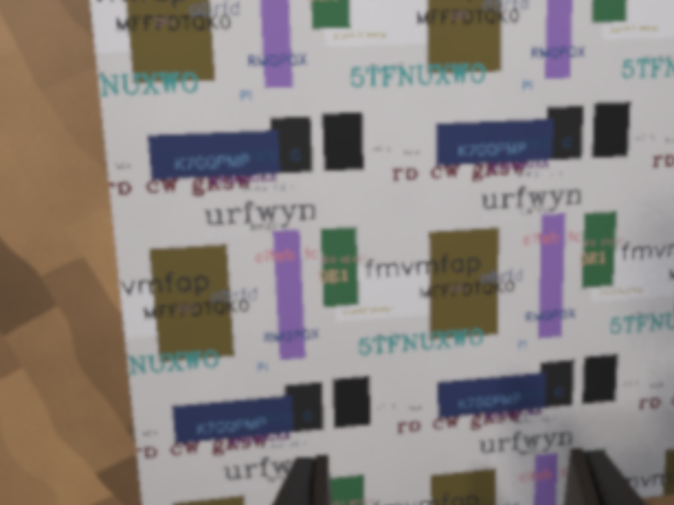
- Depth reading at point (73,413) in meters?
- around 0.266 m
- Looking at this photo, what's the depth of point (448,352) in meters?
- around 0.273 m
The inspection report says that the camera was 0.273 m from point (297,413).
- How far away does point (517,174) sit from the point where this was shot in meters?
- around 0.259 m
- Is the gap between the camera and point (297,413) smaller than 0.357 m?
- yes
